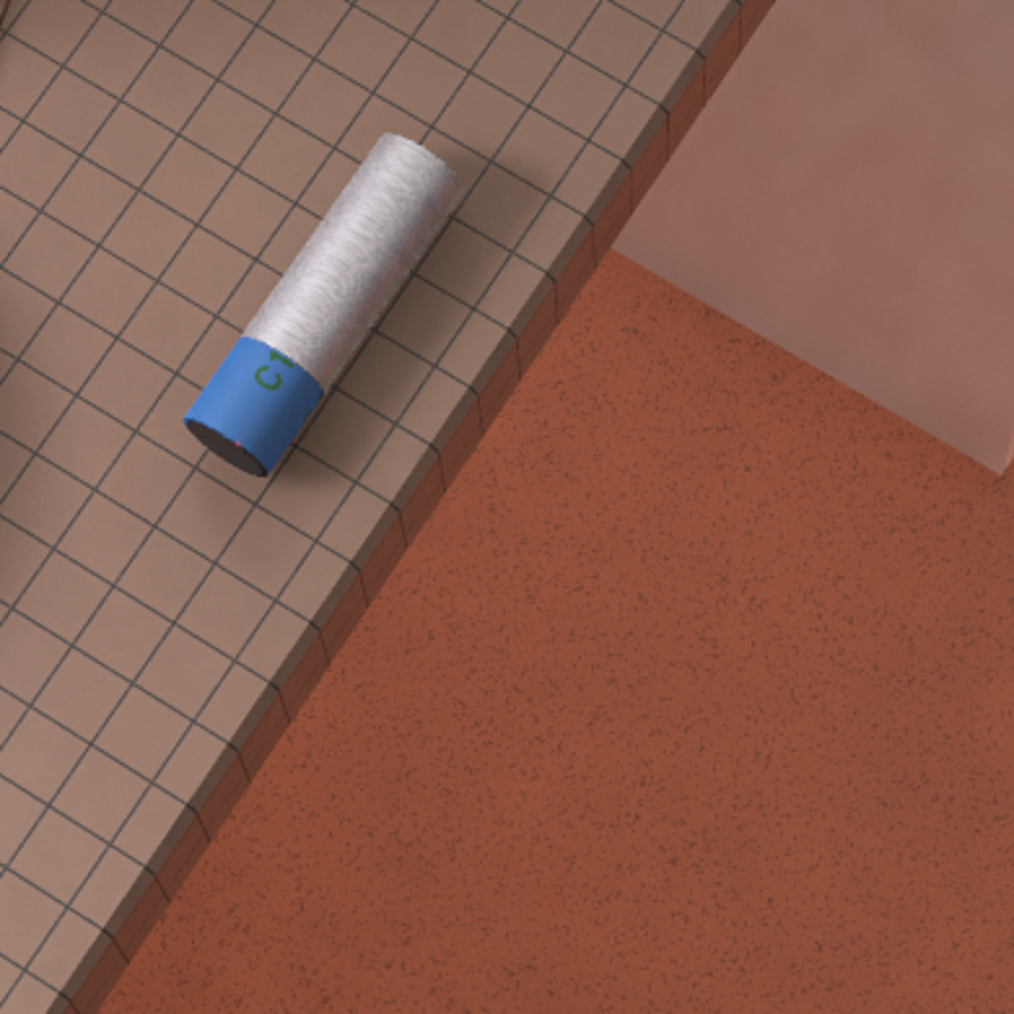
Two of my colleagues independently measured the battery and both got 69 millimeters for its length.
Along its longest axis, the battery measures 69 millimeters.
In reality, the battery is 18 millimeters wide.
